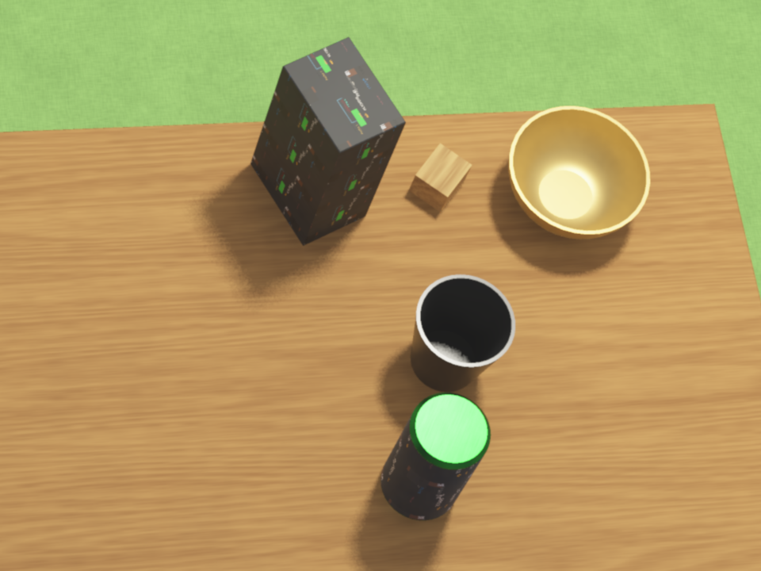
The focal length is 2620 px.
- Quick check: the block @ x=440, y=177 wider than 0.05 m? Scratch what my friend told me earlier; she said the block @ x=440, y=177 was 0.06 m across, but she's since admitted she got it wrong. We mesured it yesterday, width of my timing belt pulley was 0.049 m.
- no
